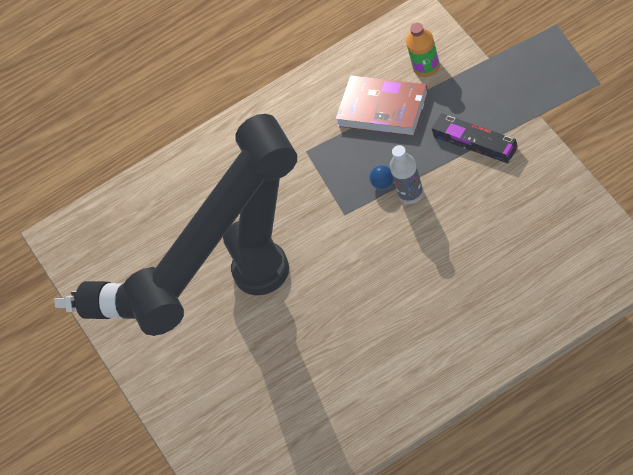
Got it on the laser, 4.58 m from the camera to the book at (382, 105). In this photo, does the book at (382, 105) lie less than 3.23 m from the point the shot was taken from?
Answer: No.
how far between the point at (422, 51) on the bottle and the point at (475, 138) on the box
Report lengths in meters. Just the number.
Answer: 0.23
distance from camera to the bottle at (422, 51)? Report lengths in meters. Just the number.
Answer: 4.57
